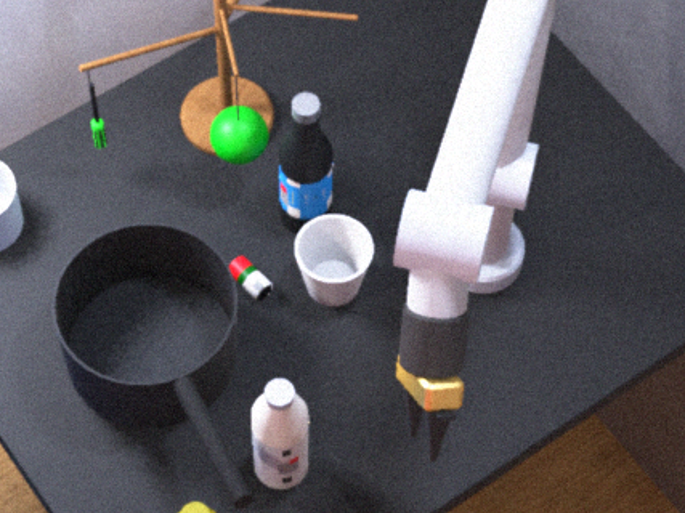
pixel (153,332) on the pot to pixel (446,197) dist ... 55cm
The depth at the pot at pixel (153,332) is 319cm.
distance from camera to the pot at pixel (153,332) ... 319cm
